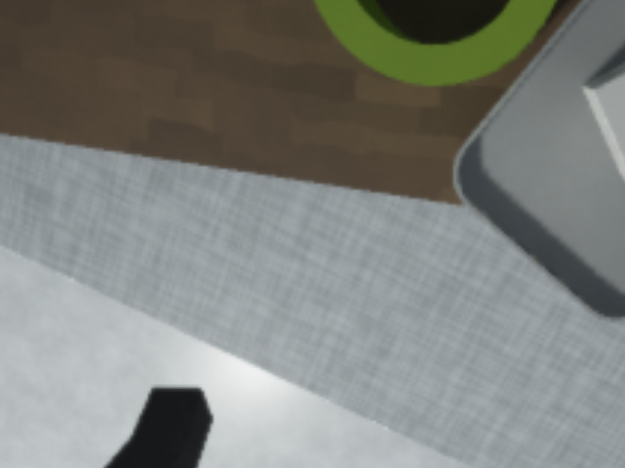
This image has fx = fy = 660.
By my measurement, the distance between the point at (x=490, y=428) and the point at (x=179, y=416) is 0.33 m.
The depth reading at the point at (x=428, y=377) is 0.41 m.
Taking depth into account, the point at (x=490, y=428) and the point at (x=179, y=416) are 0.33 m apart.
